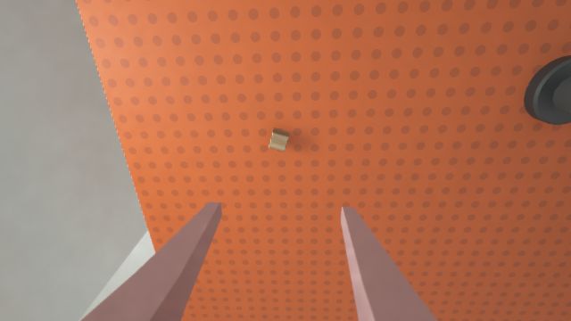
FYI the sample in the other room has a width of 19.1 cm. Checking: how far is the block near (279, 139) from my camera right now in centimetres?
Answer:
39.9
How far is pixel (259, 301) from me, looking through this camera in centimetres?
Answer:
58.8
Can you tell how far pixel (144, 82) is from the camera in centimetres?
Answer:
39.8
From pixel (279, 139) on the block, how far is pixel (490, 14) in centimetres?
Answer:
31.1
